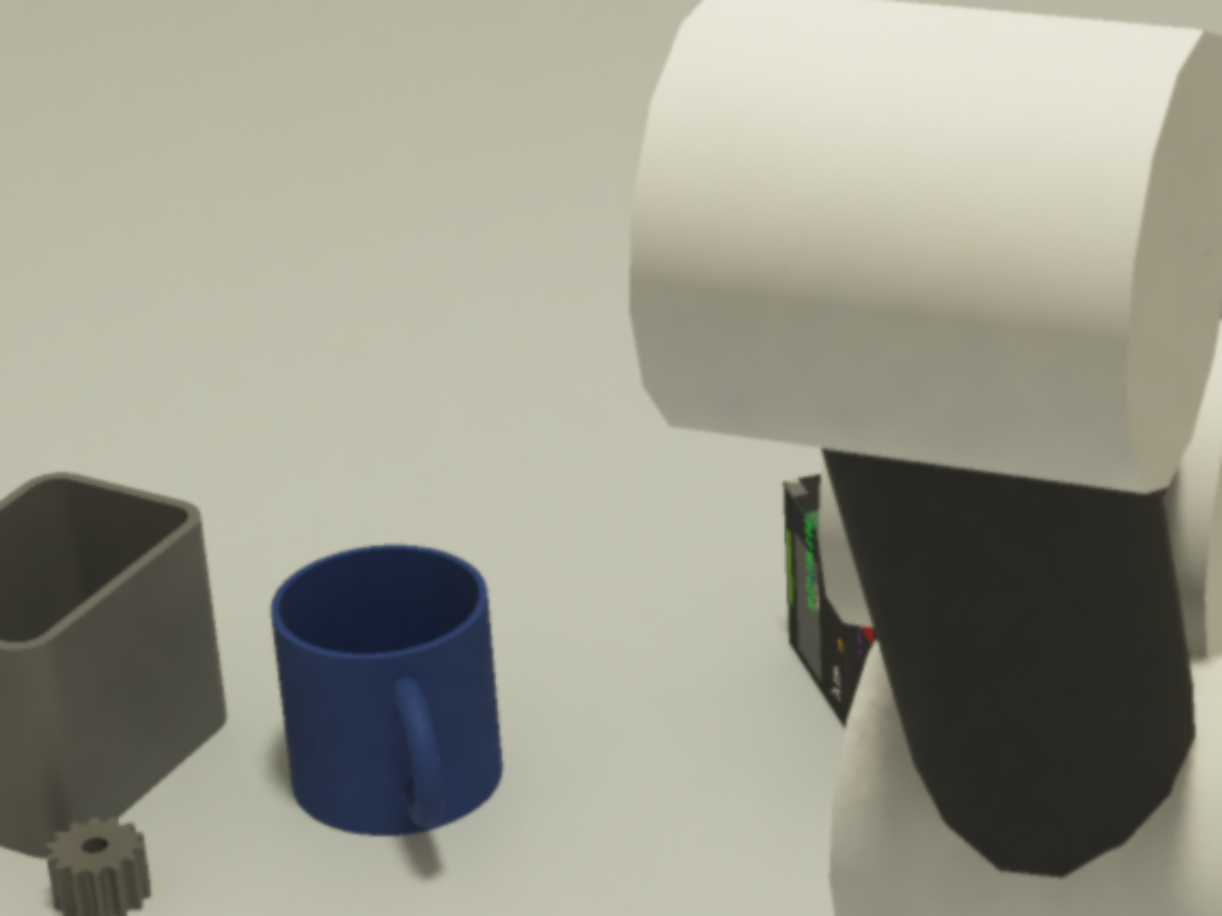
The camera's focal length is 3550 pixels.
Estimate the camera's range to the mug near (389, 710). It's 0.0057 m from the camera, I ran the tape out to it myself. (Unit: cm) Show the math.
0.0057 m can't be right, so I'll go by the picture.
Actual size: about 7.6 cm
Edge pixels: (282, 699), (494, 681)
Apparent size = sqrt((494 - 282)^2 + (699 - 681)^2) = 213 px
Depth = focal length * actual size / apparent size = 3550 * 7.6 / 213 = 126.7 cm
